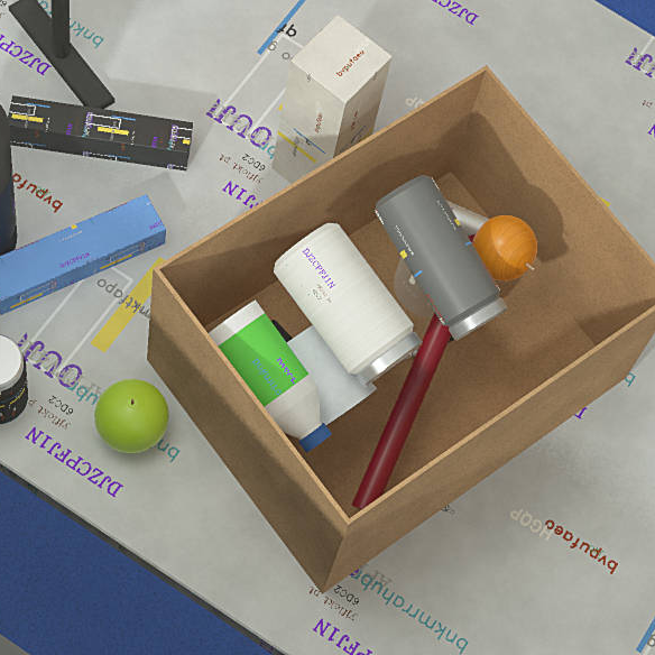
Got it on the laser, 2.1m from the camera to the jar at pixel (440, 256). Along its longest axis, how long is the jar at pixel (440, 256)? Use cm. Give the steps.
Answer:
Depth = 210.0 cm, as given
Edges: (399, 188), (481, 324)
Apparent size = sqrt((481 - 399)^2 + (324 - 188)^2) = 159 px
Focal length: about 1990 px
Real size = depth * apparent size / focal length = 210.0 * 159 / 1990 = 16.8 cm
